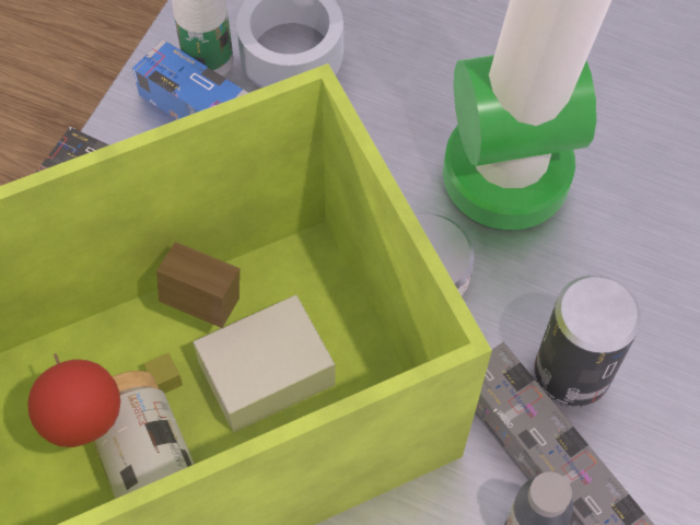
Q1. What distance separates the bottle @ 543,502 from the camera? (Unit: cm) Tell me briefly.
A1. Close to 86.4 centimeters.

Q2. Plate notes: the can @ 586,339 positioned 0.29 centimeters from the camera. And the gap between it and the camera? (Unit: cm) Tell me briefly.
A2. 0.29 centimeters can't be right. It looks like about 90.8 centimeters.

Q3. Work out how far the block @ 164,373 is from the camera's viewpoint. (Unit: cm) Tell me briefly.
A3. Around 99.7 centimeters.

